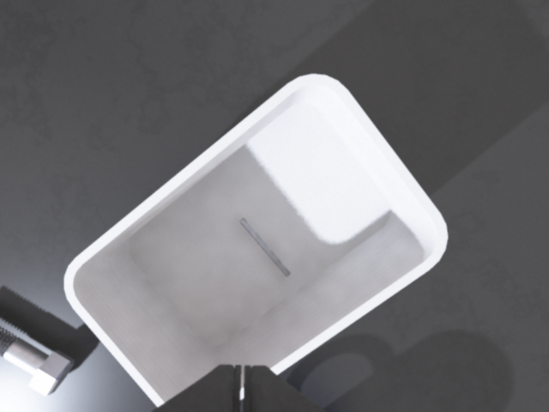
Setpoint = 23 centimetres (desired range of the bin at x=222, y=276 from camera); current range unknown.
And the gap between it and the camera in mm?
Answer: ~266 mm
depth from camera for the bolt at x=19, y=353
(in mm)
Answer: ~258 mm
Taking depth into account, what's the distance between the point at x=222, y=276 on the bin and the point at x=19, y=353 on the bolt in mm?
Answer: ~148 mm
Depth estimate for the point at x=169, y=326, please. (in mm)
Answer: ~250 mm
